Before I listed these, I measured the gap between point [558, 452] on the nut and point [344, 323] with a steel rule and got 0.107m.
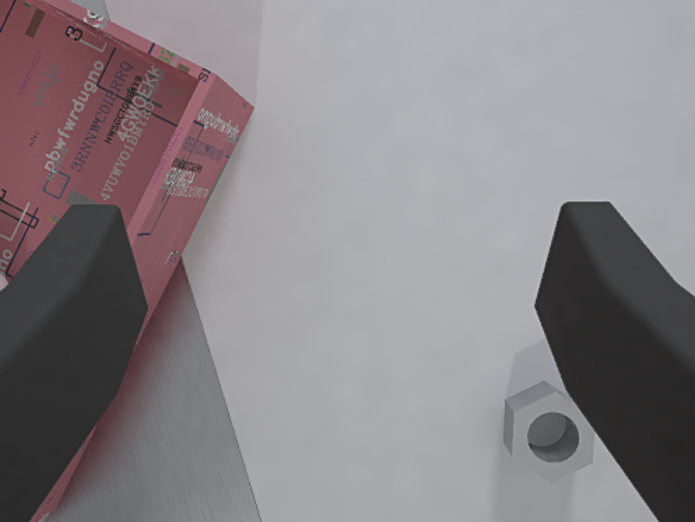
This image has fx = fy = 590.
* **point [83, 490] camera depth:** 0.283m
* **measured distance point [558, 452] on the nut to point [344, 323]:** 0.107m
